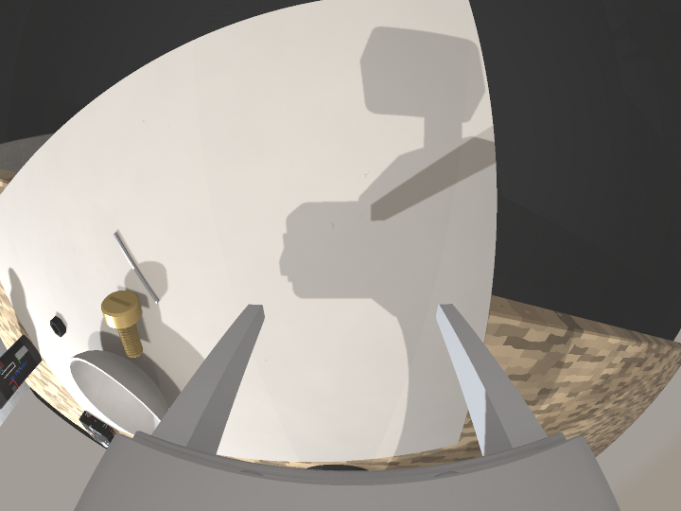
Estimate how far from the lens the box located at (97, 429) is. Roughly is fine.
0.26 metres
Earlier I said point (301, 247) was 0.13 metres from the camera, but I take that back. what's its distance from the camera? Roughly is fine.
0.14 metres
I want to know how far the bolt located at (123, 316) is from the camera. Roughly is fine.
0.14 metres
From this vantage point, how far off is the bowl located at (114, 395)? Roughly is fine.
0.2 metres
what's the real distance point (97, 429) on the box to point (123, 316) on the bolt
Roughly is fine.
0.38 metres
